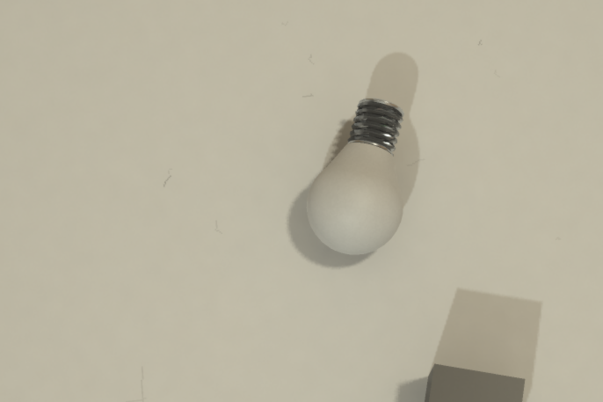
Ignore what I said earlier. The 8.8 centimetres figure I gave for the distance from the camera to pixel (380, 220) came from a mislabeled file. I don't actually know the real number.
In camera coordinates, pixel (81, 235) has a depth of 44.2 centimetres.
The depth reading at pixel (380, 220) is 41.1 centimetres.
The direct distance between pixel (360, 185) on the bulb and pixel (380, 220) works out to 1.3 centimetres.
